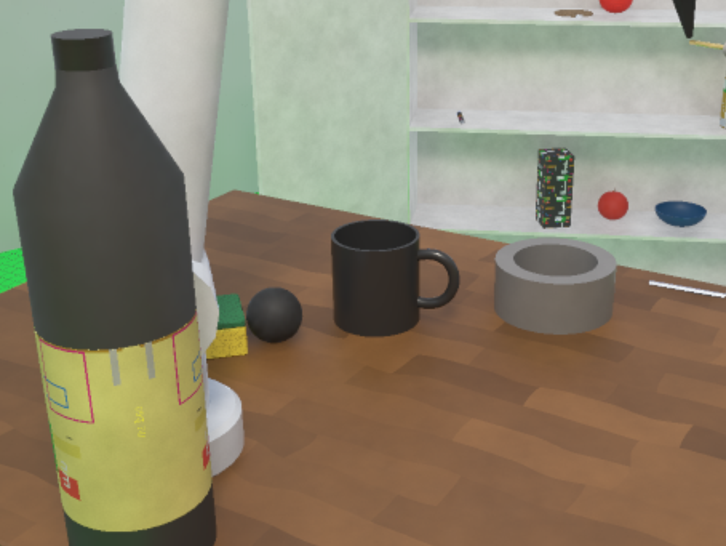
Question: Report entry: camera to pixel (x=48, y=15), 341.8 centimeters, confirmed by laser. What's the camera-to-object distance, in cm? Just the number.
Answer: 341.8

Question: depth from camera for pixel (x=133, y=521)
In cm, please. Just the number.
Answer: 65

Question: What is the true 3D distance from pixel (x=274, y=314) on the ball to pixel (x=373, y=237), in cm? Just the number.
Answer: 14.6

